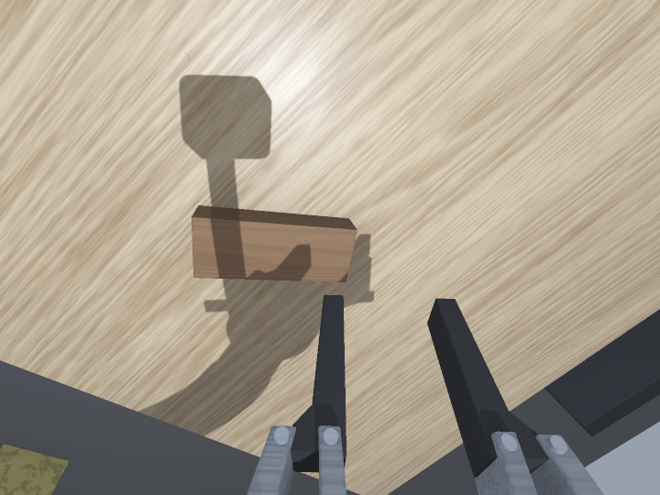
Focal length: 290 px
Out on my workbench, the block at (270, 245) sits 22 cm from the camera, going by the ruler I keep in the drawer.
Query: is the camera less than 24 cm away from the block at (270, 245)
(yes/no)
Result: yes
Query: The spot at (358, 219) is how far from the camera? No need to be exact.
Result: about 25 cm
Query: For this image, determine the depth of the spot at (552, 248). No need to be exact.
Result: about 32 cm
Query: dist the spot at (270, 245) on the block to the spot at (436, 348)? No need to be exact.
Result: about 13 cm
